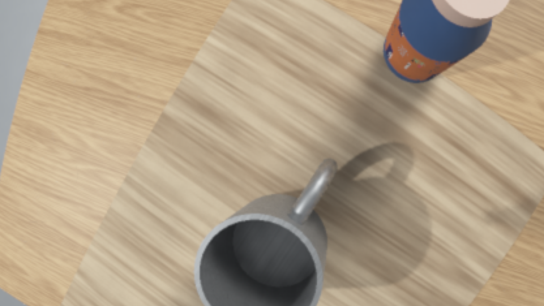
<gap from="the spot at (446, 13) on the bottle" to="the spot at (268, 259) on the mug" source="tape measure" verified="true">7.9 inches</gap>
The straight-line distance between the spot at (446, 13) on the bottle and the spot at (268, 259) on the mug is 7.9 inches.
